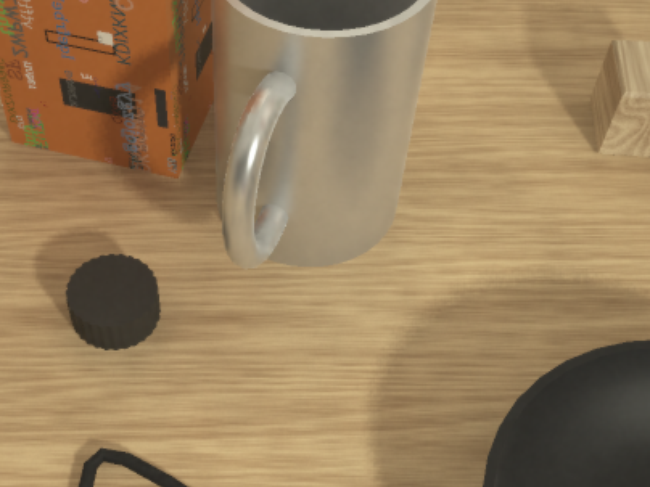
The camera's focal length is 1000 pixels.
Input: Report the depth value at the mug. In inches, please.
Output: about 11.5 in
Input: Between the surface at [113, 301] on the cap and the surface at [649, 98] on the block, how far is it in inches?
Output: about 8.2 in
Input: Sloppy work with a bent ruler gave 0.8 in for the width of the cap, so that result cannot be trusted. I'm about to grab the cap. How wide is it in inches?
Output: about 1.2 in
